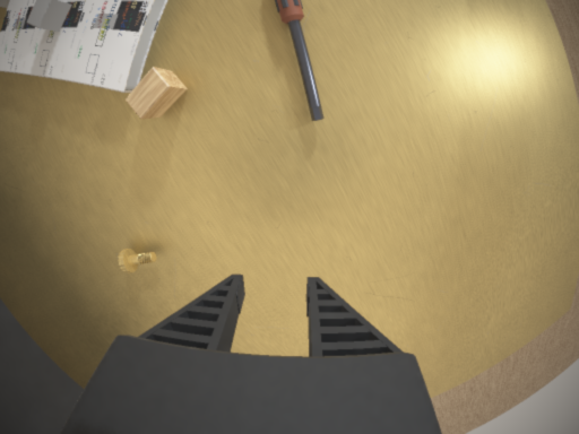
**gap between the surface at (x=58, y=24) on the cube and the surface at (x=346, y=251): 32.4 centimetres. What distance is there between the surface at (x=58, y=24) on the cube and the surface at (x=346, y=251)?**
32.4 centimetres

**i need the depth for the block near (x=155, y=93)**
14.4 centimetres

